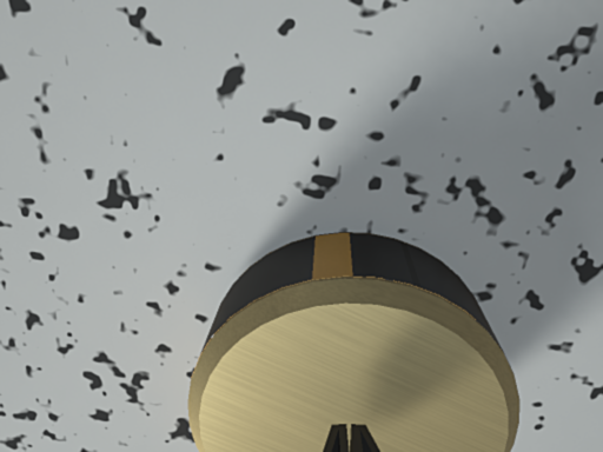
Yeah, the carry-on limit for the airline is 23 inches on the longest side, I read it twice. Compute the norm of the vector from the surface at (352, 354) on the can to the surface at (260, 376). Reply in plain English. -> approx 0.9 inches
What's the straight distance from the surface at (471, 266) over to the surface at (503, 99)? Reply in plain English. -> I'd say 1.9 inches.
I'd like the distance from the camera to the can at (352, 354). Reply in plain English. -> Depth: 4.5 inches.
